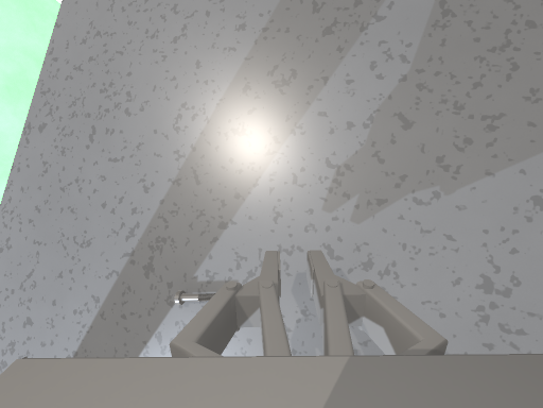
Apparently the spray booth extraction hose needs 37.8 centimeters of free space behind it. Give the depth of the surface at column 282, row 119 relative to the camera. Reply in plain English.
That's 17.8 centimeters.
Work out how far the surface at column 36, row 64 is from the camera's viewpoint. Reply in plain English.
The camera is 46 centimeters from the surface at column 36, row 64.
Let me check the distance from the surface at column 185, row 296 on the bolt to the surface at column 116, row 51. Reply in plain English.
Around 22.2 centimeters, point to point.
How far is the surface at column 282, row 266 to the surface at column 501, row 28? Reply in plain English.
Straight line: 20 centimeters.
